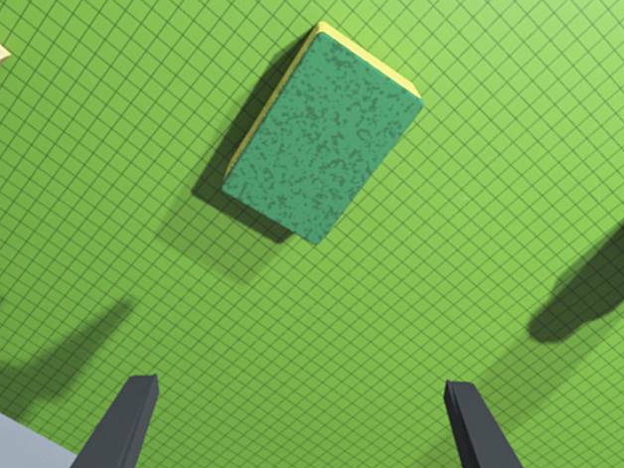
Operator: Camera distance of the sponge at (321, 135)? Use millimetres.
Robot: 286
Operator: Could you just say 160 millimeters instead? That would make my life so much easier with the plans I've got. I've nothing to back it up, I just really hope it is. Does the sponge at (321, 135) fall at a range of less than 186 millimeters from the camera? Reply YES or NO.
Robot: NO
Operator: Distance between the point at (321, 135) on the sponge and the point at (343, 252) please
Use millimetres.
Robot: 97
